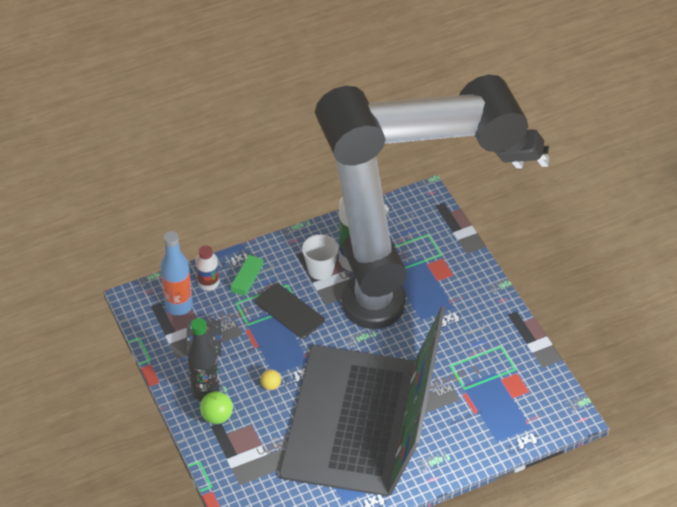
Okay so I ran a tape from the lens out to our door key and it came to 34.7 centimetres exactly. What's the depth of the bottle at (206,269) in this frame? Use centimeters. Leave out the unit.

377

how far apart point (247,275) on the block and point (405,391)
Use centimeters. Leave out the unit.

46

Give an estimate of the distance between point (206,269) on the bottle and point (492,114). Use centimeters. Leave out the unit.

77

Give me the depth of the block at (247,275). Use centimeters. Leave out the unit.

383

